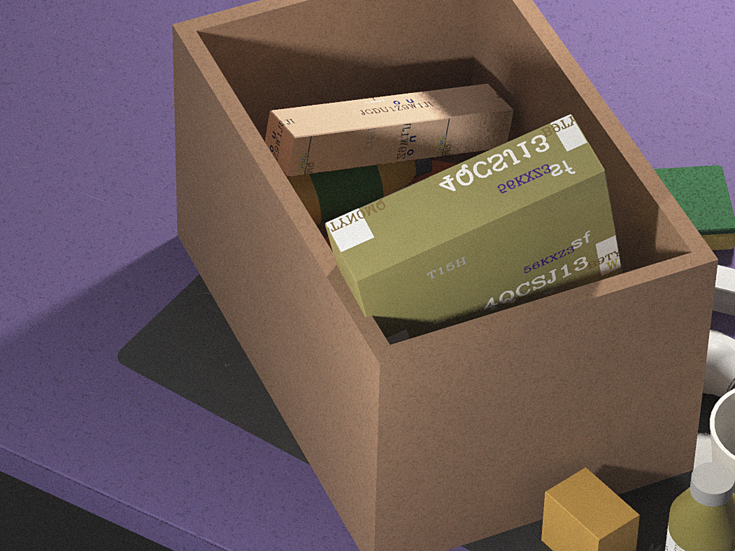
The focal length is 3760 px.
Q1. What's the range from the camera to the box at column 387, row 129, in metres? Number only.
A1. 2.82

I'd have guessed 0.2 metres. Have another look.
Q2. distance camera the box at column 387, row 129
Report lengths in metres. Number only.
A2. 2.82

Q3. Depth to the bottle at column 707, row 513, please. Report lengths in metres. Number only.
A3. 2.62

